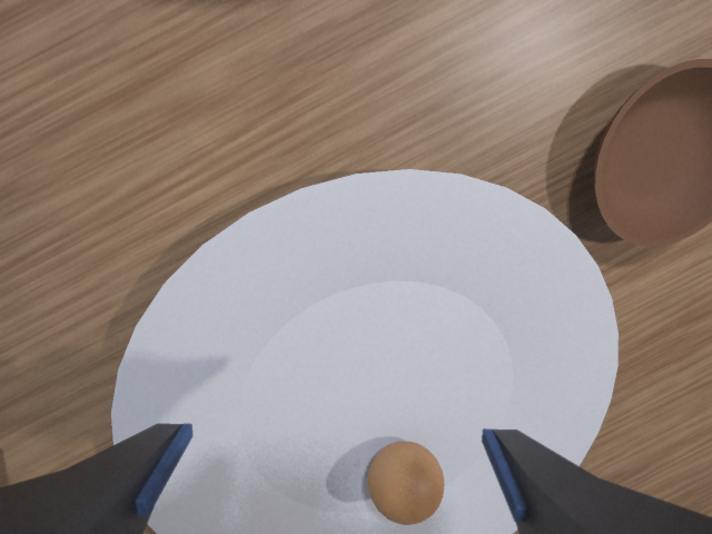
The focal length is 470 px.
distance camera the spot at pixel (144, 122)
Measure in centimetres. 17.5
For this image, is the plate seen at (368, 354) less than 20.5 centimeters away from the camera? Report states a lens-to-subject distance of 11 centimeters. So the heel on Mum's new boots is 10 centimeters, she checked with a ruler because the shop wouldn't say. yes
